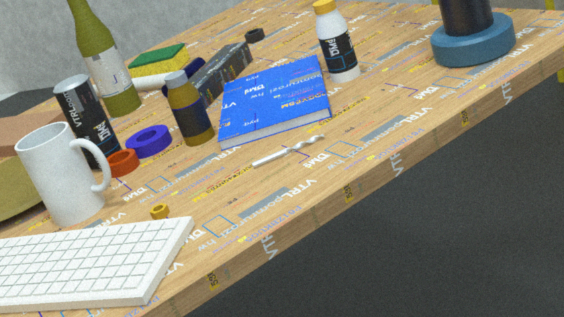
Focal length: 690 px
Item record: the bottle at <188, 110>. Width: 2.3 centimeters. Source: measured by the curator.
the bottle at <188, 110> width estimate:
2.3 centimeters
